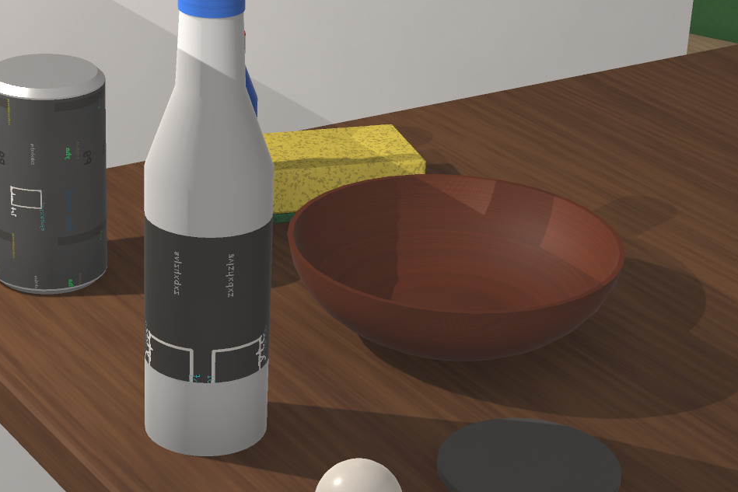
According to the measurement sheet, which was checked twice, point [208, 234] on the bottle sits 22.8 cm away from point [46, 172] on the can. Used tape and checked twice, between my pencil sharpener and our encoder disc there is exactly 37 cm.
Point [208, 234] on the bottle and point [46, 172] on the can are 22.8 cm apart.
